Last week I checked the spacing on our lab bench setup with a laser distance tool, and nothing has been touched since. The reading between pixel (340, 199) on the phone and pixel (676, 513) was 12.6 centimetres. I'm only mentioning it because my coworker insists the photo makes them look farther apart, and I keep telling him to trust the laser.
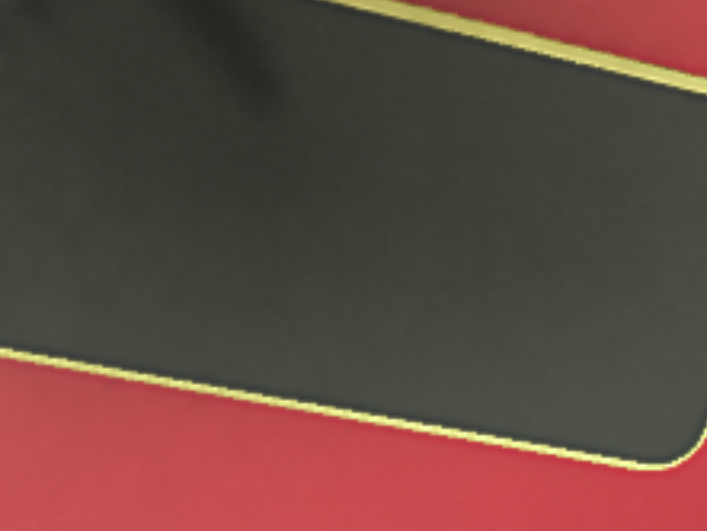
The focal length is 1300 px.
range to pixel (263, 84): 25.6 centimetres
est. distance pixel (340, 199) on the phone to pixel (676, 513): 12.6 centimetres
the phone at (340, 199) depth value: 26.9 centimetres
